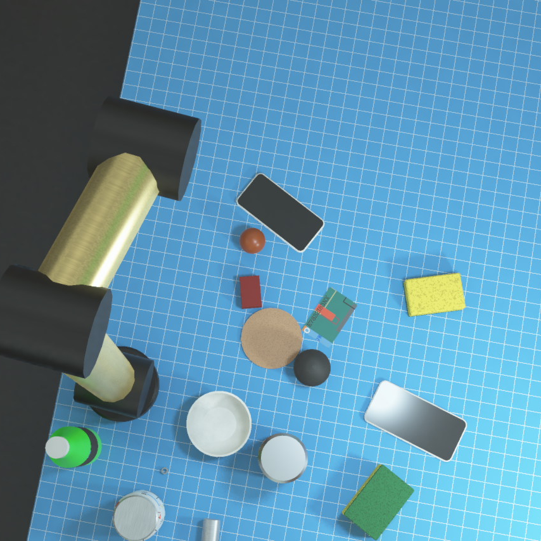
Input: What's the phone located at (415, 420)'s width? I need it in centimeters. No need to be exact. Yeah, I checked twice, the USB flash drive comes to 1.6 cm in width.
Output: 7 cm
